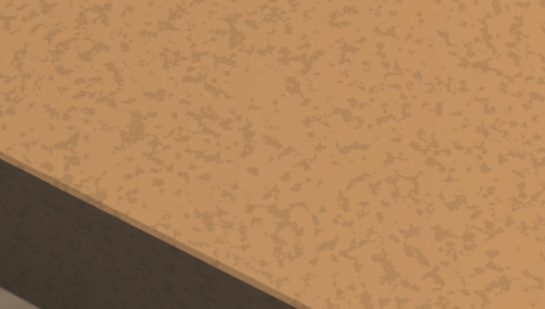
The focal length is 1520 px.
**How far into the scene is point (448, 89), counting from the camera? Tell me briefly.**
It's 0.262 meters away.

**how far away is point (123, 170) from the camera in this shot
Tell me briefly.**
0.252 meters from the camera.

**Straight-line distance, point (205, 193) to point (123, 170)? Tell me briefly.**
Close to 0.015 meters.

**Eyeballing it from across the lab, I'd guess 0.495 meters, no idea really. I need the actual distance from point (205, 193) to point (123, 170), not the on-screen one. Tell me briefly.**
0.015 meters

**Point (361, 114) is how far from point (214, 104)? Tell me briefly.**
0.025 meters or so.

